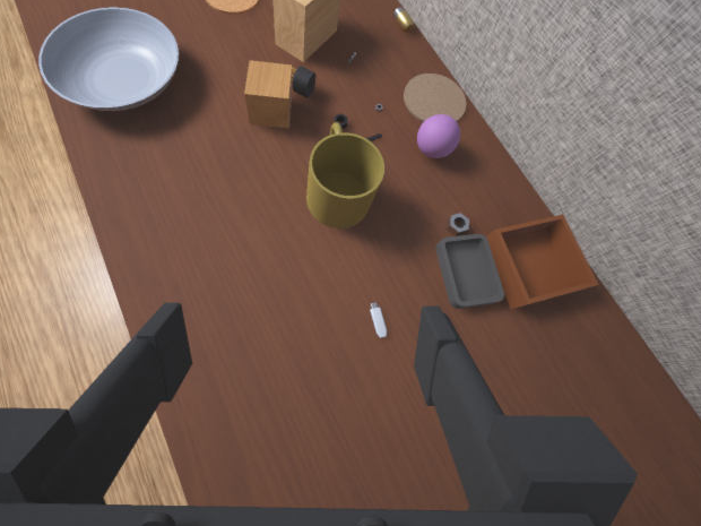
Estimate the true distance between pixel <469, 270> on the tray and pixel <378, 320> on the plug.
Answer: 145 mm
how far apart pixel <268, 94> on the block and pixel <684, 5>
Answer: 619 mm
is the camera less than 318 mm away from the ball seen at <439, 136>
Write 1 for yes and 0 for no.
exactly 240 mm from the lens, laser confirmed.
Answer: 1
